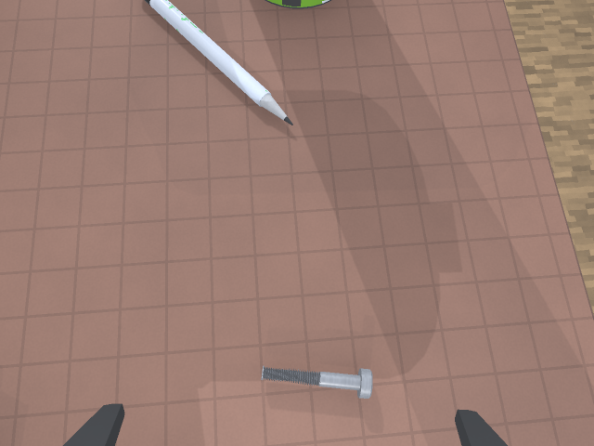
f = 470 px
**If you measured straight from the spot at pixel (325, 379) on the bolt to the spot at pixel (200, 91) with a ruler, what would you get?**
12.6cm

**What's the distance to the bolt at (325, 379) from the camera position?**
15.8cm

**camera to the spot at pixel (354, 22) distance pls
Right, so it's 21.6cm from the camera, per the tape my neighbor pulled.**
21.6cm

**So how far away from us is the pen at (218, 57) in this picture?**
19.9cm

